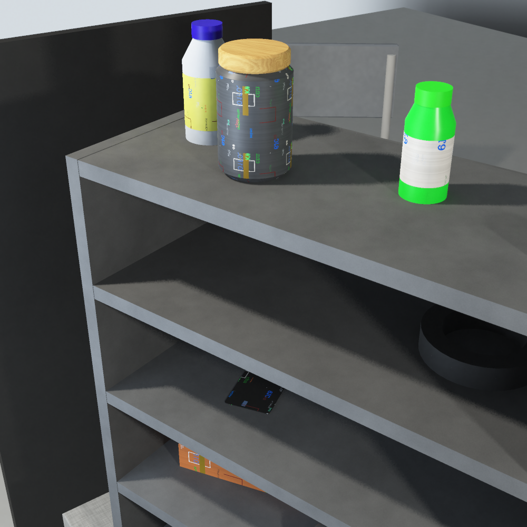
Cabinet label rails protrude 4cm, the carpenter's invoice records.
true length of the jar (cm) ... 13
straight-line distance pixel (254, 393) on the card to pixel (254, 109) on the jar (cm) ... 36
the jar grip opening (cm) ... 7
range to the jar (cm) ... 68
